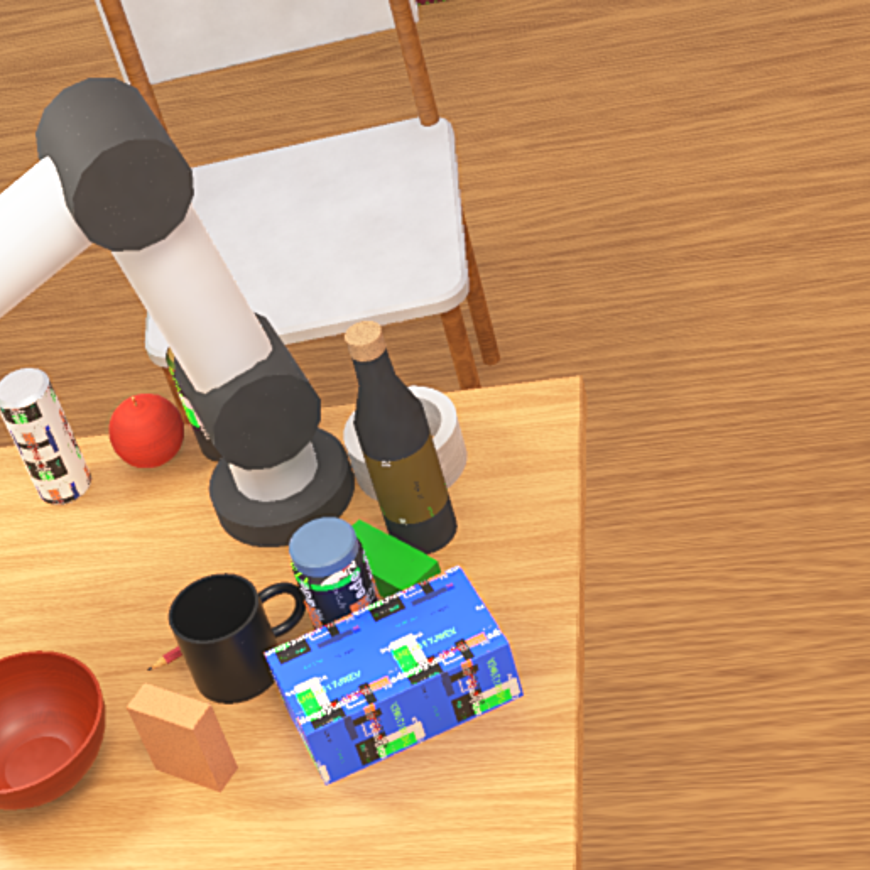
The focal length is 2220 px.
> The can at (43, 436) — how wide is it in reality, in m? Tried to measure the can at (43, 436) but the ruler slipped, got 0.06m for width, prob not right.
0.05m
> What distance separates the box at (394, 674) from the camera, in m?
1.74m
